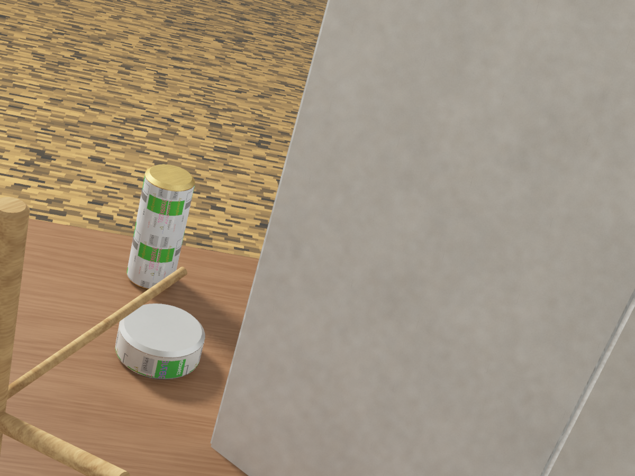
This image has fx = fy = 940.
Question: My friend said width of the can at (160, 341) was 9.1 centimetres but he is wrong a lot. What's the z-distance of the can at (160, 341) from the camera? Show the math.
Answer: Actual span ≈ 8.2 cm
Endpoints: (117, 333), (201, 349)
Span in pixels = √((201 - 117)² + (349 - 333)²) = 86 px
Distance from the camera = focal length · actual span / span in pixels = 940 · 8.2 / 86 = 89.6 cm
